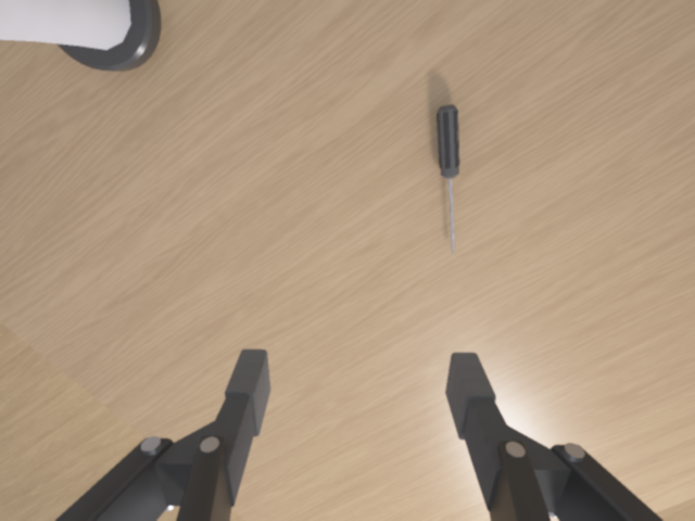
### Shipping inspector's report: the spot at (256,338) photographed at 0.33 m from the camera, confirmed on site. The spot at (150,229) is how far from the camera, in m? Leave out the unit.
0.292

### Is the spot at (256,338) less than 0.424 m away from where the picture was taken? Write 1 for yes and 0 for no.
1

